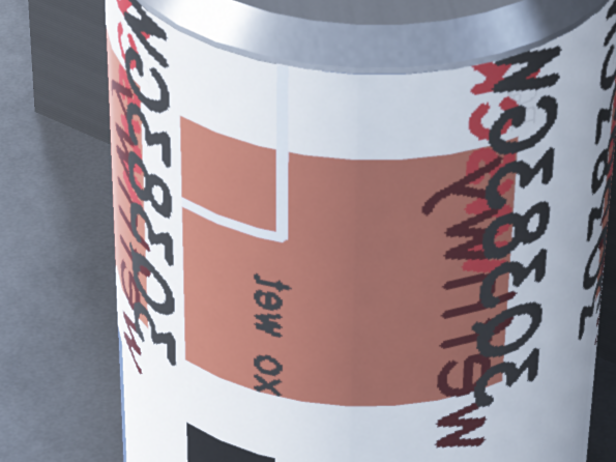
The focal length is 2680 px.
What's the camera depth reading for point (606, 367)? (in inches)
18.3 inches
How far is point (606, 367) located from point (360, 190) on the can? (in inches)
4.7 inches
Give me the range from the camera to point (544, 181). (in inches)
14.4 inches
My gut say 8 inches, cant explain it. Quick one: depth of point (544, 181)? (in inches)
14.4 inches
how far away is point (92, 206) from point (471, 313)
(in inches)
5.7 inches
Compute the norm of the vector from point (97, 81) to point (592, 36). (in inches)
6.7 inches
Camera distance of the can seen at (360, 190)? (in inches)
14 inches
